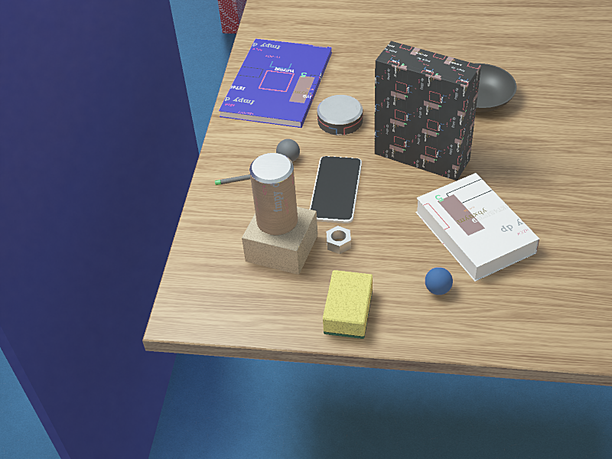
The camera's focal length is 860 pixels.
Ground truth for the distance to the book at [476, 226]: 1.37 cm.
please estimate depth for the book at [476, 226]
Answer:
About 1.37 m, going by the photo. Is 1.37 cm a typo?
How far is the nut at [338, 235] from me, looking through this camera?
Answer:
1.41 m
